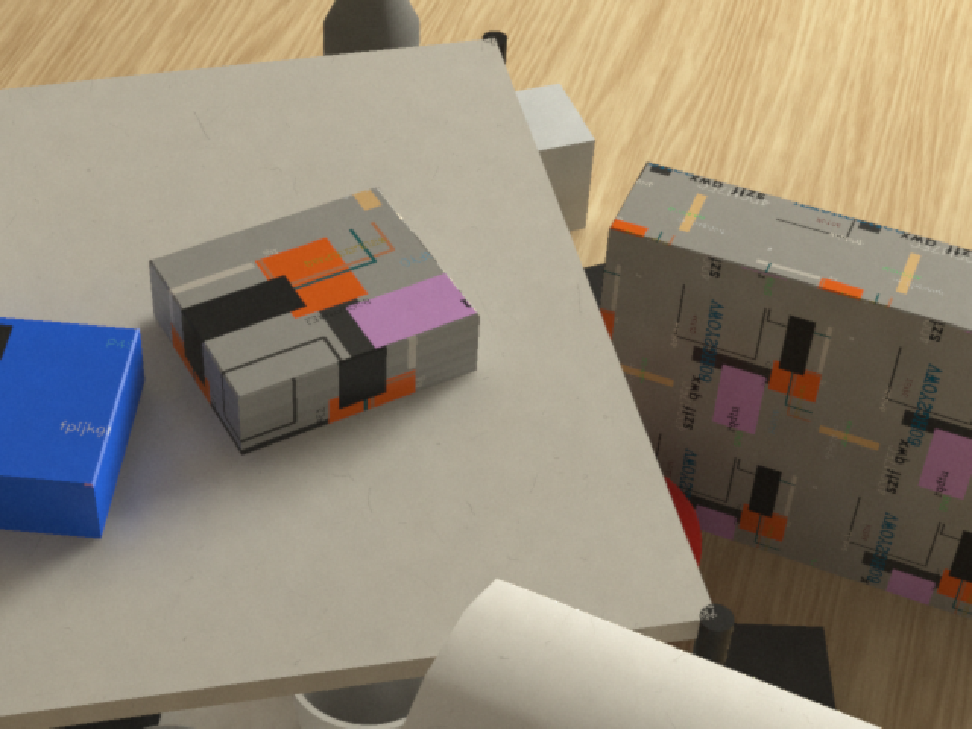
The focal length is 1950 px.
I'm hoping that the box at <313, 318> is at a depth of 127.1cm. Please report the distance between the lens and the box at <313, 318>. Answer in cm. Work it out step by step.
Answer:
Real span ≈ 9.4 cm
Endpoints: (184, 362), (441, 268)
Apparent span = √((441 − 184)² + (362 − 268)²) = 274 px
Distance from the camera = focal length × real span ÷ apparent span = 1950 × 9.4 ÷ 274 = 66.9 cm
